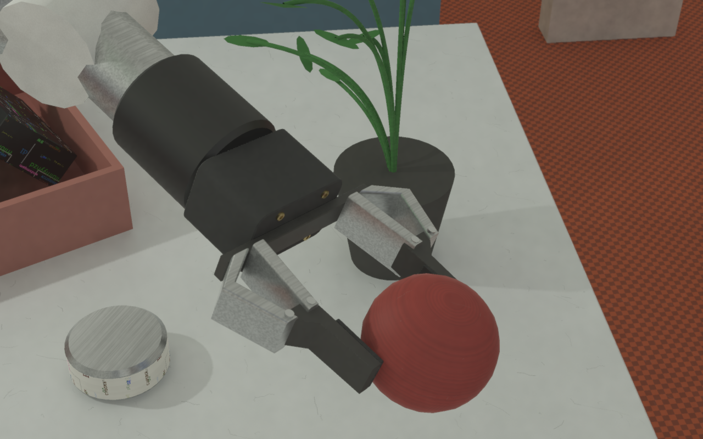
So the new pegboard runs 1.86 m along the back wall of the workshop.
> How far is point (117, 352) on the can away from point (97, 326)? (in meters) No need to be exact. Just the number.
0.04
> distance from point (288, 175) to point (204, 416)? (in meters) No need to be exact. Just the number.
0.39
